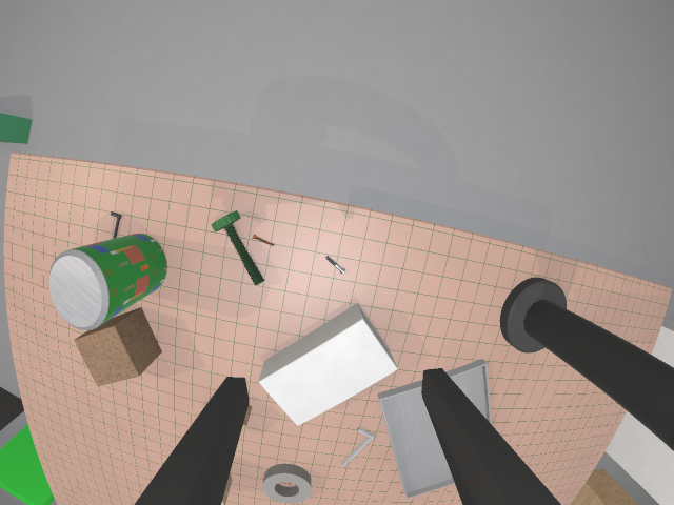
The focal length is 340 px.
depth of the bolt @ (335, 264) About 33.9 cm.
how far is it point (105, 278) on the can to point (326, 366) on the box About 20.7 cm.
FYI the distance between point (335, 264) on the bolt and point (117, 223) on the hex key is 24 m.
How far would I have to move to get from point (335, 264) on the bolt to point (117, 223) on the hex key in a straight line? 24 m can't be right. It looks like about 24 cm.
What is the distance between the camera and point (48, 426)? About 36.2 cm.
